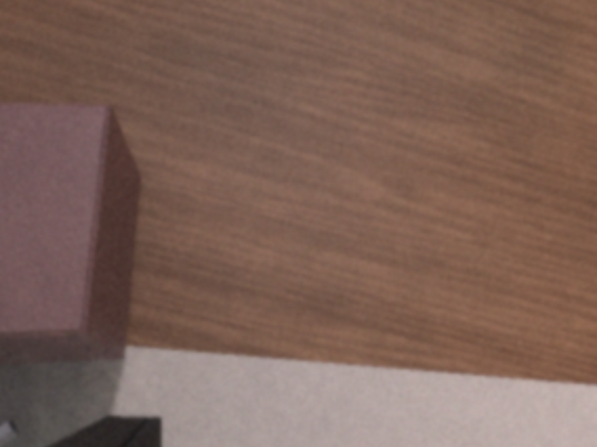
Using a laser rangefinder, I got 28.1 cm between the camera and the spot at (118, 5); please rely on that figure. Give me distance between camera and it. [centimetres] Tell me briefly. Relative to the camera, the spot at (118, 5) sits at a depth of 28.1 cm.
